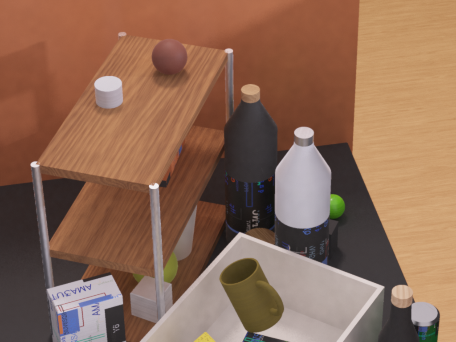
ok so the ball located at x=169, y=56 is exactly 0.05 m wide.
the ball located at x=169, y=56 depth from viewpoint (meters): 2.06
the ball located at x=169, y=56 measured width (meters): 0.05
